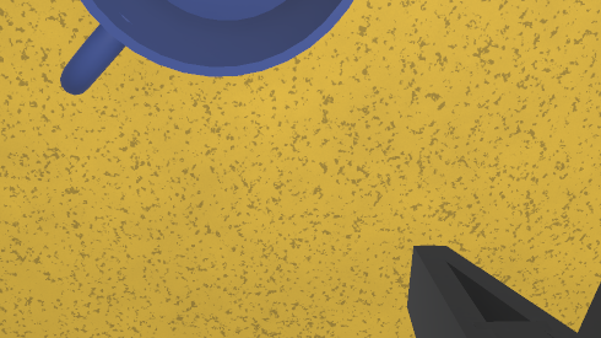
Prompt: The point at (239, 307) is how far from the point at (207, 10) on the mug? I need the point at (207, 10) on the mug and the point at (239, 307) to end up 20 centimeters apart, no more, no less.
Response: 16 centimeters

